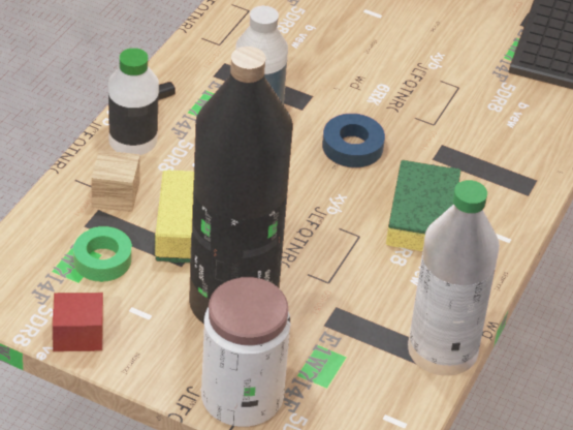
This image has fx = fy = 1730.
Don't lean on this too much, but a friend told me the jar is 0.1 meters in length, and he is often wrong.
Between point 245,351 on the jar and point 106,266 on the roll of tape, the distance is 0.24 meters.
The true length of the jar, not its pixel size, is 0.14 meters.
